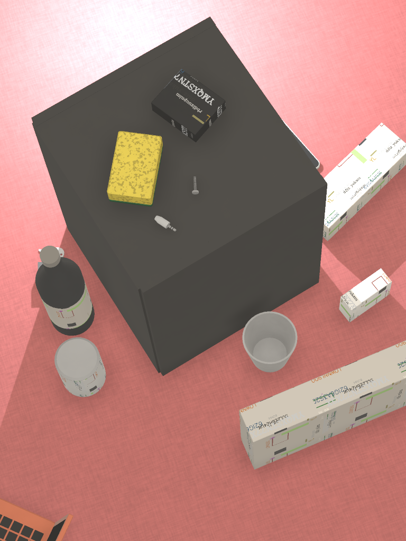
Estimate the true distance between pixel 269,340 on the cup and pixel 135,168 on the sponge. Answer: 0.52 metres.
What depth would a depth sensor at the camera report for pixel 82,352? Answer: 2.57 metres.
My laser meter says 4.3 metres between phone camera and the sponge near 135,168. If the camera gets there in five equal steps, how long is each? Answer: 0.86 metres.
